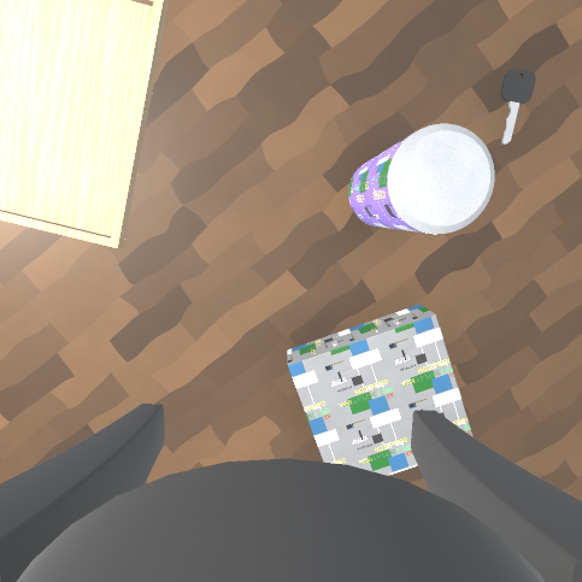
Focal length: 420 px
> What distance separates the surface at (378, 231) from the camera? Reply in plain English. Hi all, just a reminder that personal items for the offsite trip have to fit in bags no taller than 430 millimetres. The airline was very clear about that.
Maybe 342 millimetres.
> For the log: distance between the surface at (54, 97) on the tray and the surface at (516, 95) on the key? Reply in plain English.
approx 349 millimetres
